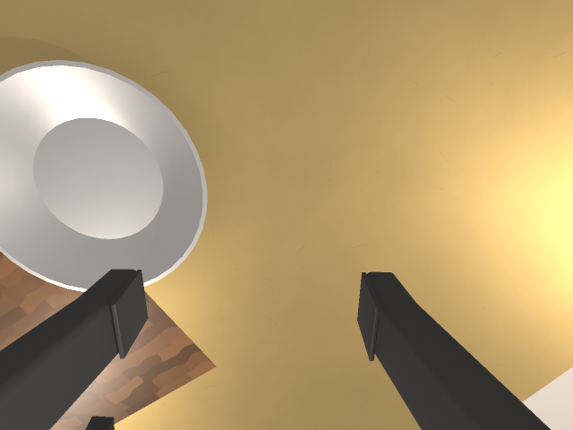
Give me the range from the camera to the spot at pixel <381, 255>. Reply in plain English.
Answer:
The spot at pixel <381, 255> sits about 299 mm away.
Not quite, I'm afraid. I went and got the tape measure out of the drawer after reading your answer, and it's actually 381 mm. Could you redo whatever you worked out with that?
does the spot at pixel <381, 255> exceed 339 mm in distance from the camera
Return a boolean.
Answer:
True
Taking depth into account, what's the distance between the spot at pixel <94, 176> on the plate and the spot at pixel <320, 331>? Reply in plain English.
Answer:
285 mm
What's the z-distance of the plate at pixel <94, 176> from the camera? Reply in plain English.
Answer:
331 mm.
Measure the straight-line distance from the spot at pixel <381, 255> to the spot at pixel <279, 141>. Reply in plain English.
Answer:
I get 161 mm.
